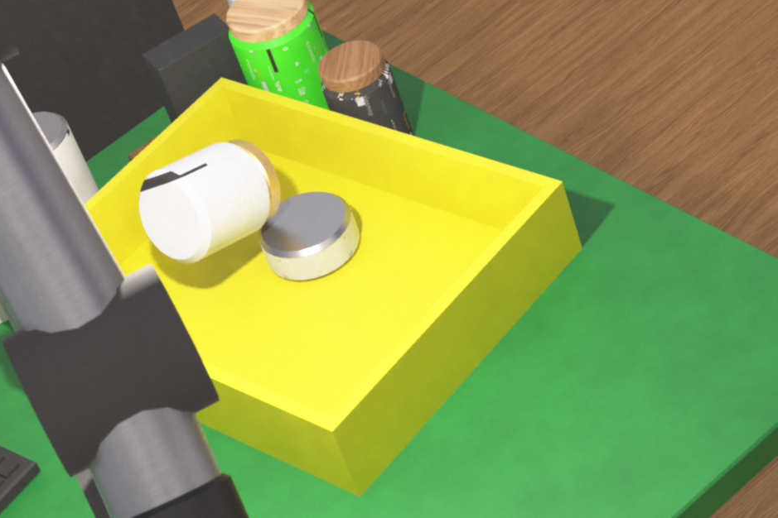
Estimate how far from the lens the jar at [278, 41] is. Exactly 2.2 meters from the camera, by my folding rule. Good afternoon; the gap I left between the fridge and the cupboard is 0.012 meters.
2.2 meters
